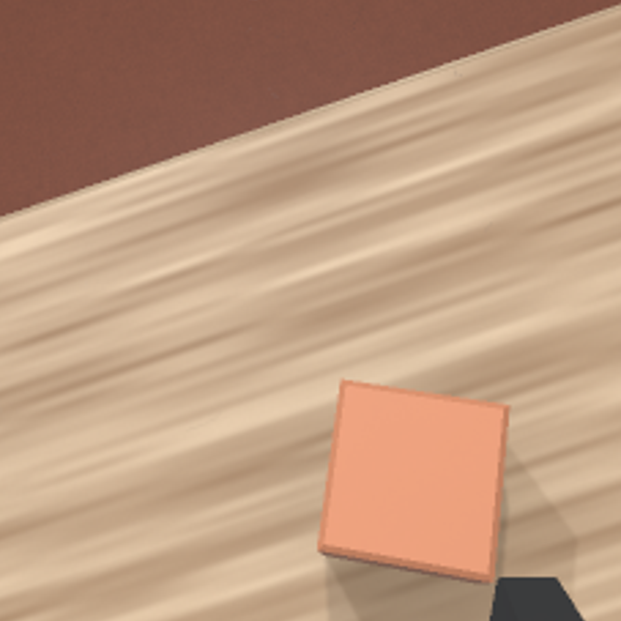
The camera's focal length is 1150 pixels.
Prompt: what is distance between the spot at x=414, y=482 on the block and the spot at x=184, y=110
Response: Roughly 98.1 cm

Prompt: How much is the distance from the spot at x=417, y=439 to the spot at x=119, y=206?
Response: Roughly 7.7 cm

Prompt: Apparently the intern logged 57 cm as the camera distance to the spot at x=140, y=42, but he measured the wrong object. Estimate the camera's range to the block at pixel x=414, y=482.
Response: Roughly 18 cm

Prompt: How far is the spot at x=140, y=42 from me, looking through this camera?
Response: Roughly 114.5 cm

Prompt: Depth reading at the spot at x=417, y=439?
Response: Roughly 18.1 cm

